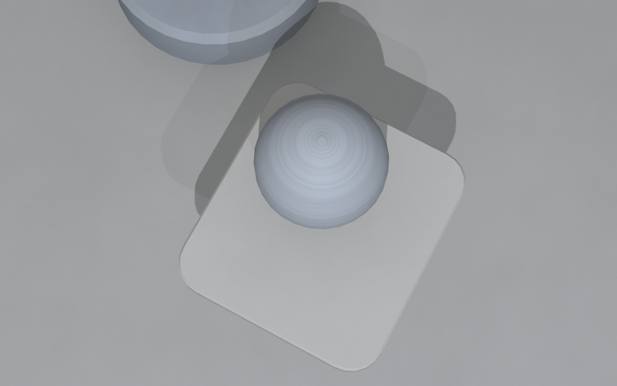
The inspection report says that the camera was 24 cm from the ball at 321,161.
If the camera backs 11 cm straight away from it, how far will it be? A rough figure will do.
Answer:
35 cm.
